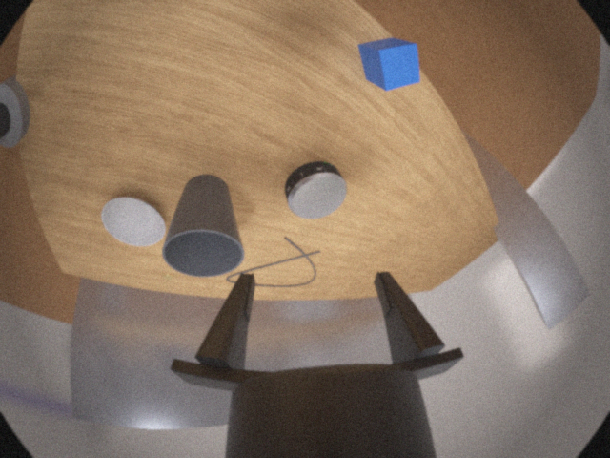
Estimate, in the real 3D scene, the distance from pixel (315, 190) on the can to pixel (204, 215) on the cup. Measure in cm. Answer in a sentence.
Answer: Taking depth into account, pixel (315, 190) on the can and pixel (204, 215) on the cup are 14.2 centimeters apart.
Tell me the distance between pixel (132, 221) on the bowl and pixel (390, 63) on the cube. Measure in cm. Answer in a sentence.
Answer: Between pixel (132, 221) on the bowl and pixel (390, 63) on the cube, the distance is 38.7 centimeters.
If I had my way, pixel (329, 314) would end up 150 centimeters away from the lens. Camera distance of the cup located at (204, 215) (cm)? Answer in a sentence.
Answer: The cup located at (204, 215) has a depth from the camera of 20 centimeters.
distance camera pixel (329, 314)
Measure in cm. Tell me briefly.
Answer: The distance from the camera to pixel (329, 314) is 94.3 centimeters.
